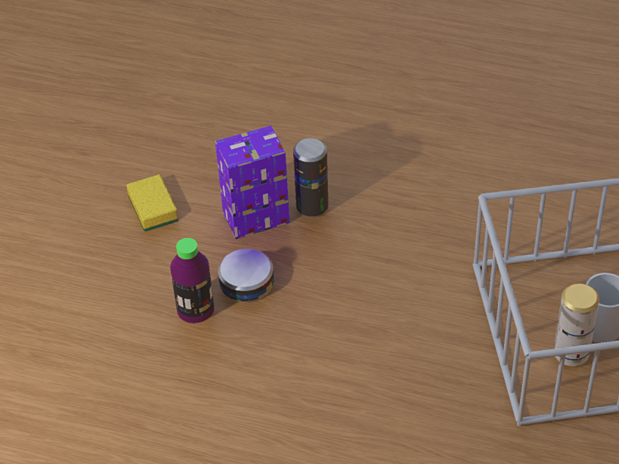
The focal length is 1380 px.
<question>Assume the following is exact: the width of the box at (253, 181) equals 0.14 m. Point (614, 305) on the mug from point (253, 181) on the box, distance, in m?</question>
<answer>0.77 m</answer>
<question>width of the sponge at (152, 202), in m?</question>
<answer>0.08 m</answer>
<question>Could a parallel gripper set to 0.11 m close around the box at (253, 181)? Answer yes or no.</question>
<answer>no</answer>
